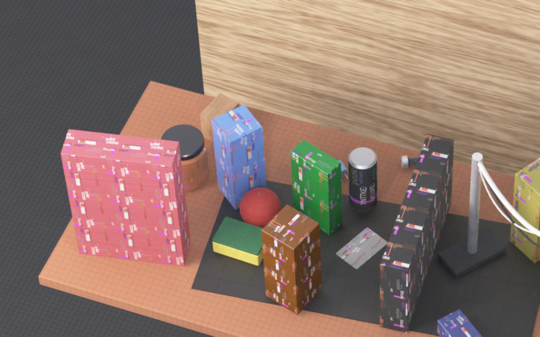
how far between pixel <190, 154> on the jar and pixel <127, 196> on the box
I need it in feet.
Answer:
0.7
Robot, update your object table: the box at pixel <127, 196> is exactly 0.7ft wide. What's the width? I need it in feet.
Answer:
0.7
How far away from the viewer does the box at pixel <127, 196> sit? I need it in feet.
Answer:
11.9
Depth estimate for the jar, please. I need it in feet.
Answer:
12.5
